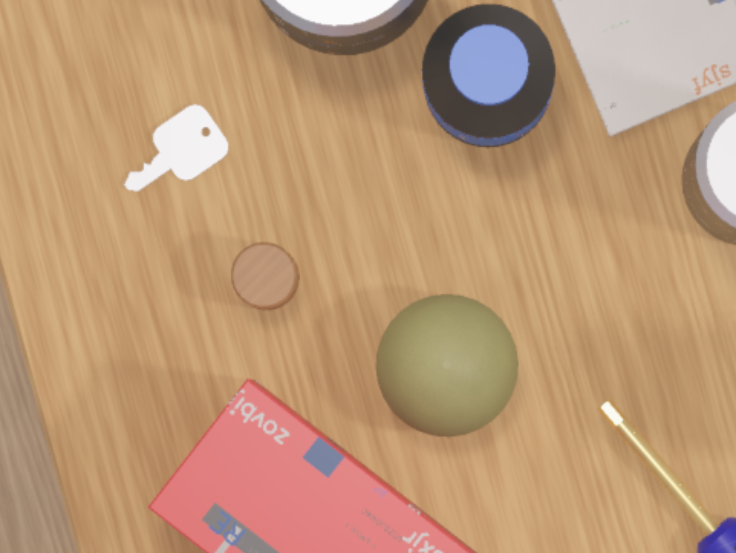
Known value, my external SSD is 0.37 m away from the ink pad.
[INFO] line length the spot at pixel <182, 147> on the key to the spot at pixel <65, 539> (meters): 0.71
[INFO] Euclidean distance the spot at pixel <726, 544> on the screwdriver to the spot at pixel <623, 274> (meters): 0.12
